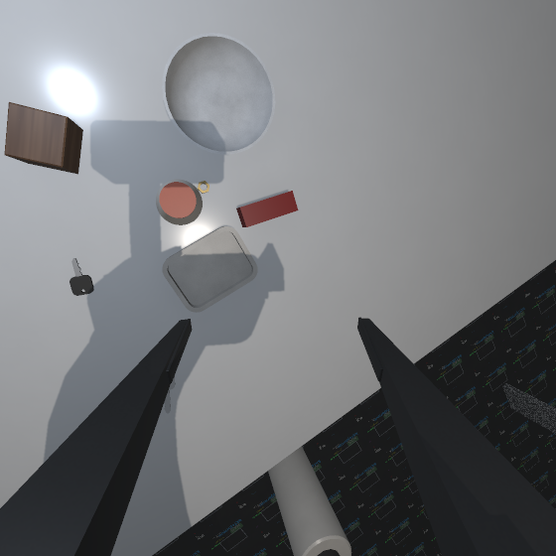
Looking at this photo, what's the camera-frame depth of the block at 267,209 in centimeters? 37.2cm
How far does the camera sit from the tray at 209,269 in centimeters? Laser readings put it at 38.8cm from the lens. 38.8cm
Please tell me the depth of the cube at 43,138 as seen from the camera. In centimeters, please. 28.8cm
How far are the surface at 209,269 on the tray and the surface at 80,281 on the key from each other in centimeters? 14.1cm
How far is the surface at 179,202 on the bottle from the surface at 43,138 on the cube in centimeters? 14.6cm
